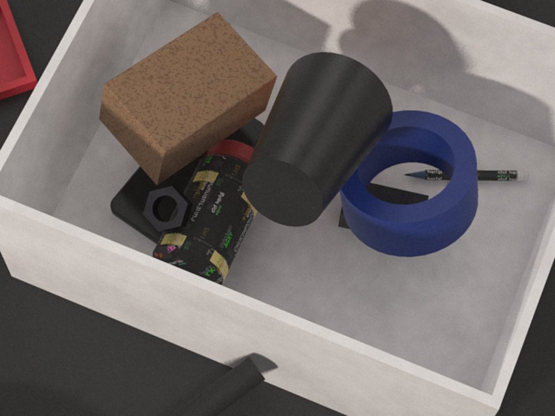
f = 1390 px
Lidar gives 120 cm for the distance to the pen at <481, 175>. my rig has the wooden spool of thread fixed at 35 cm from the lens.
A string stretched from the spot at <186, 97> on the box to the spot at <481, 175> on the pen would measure 27.5 cm.
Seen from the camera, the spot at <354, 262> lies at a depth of 117.5 cm.
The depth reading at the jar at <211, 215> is 110.9 cm.
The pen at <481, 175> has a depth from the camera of 120 cm.
